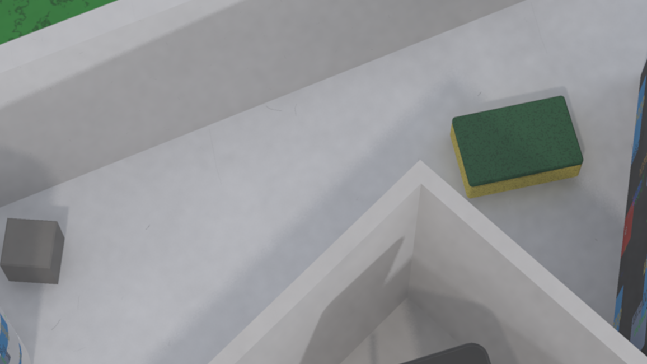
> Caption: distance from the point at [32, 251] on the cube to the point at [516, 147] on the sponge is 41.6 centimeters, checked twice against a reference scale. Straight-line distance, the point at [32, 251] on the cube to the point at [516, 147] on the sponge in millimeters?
416 millimetres
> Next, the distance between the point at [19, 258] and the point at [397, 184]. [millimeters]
around 368 millimetres
